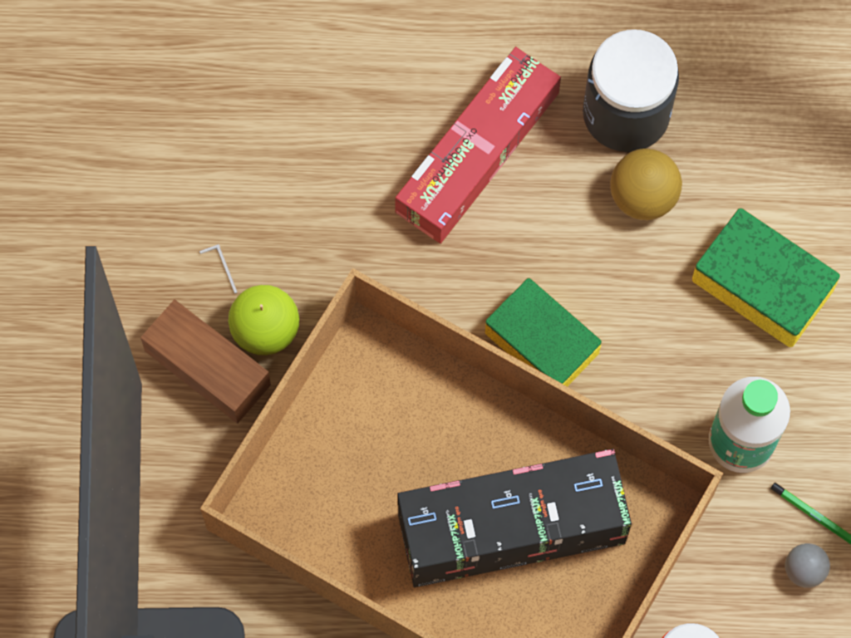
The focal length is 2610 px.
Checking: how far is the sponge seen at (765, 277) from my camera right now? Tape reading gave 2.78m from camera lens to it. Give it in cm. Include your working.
Distance from the camera = 278.0 cm (given)
Answer: 278.0 cm
